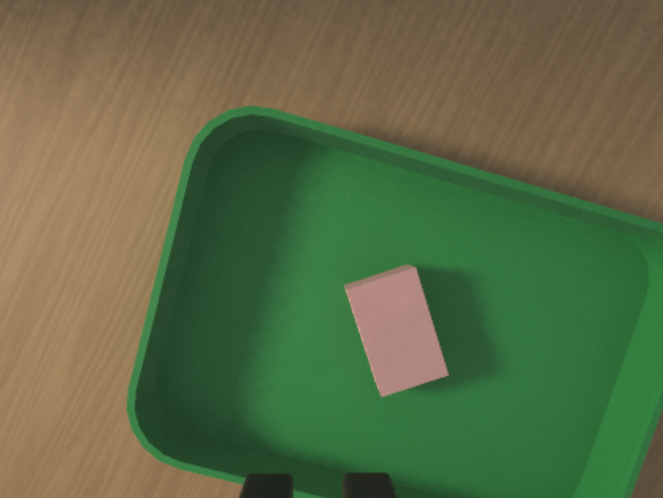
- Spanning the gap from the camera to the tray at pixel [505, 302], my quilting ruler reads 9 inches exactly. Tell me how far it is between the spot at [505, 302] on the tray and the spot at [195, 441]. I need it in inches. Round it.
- 7 inches.
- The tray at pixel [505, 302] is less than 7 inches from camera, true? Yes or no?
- No.
